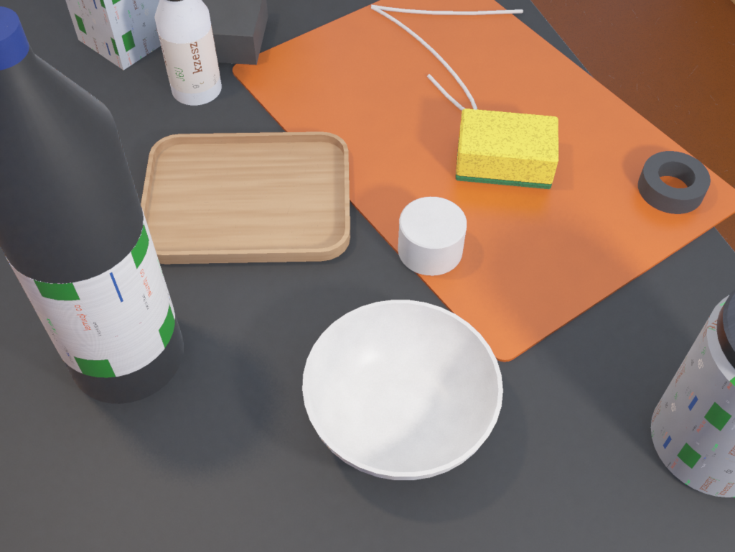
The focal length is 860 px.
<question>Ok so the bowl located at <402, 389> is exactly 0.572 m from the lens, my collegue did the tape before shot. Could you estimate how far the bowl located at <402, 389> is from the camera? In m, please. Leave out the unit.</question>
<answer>0.572</answer>
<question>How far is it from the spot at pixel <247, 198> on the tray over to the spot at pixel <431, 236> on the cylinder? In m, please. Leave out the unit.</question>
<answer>0.154</answer>
